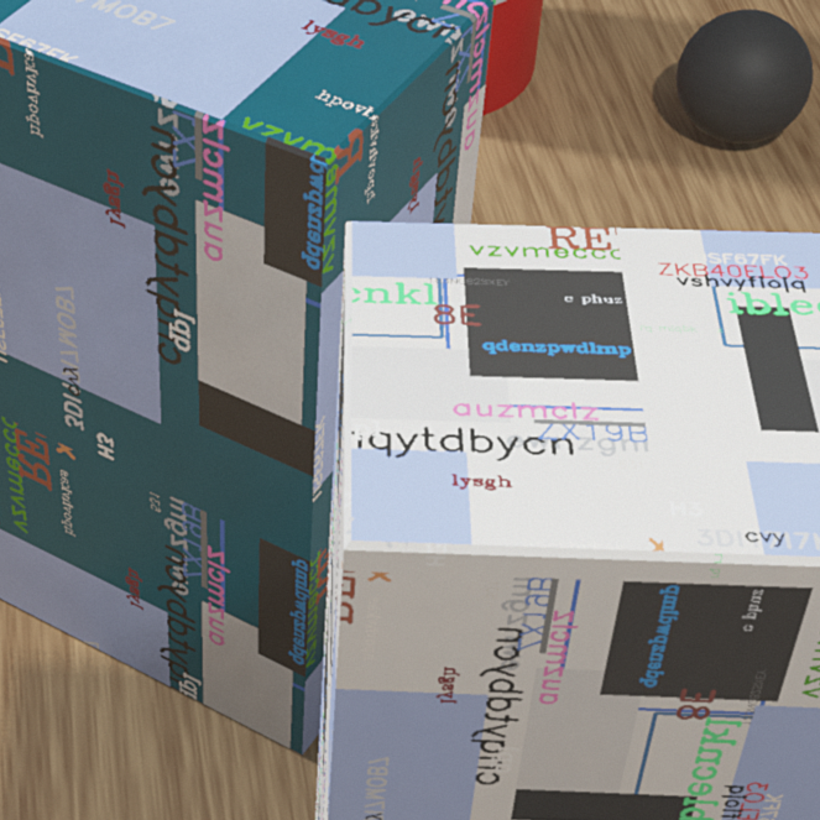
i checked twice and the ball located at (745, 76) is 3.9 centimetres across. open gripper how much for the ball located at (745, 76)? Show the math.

Real size = 3.9 cm, as given
No estimate is needed, so the answer is 3.9 cm.
